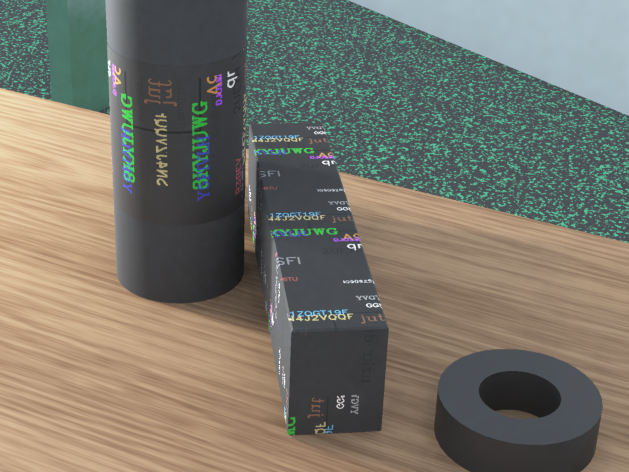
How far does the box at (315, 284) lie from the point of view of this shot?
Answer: Approximately 53.2 centimeters.
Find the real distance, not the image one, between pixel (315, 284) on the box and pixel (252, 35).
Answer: Approximately 408.1 centimeters.
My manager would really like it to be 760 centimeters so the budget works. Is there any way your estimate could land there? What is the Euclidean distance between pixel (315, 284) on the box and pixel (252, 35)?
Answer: Approximately 408.1 centimeters.
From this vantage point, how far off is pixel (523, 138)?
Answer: Approximately 388.6 centimeters.
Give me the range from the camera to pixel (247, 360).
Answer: Approximately 57.1 centimeters.
